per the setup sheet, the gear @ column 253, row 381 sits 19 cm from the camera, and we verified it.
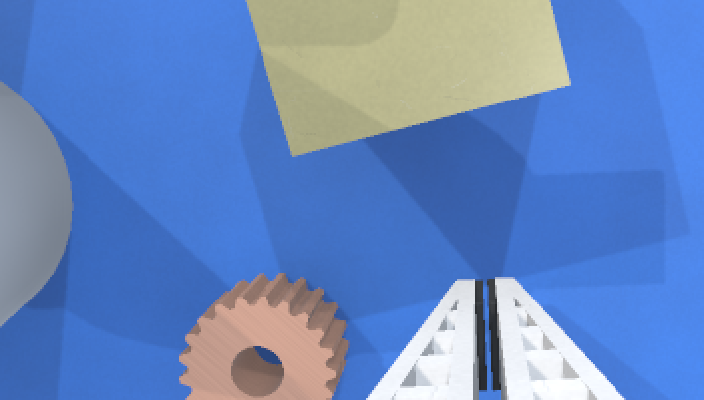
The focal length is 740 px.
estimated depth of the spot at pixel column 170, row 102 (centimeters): 19
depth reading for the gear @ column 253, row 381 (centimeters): 19
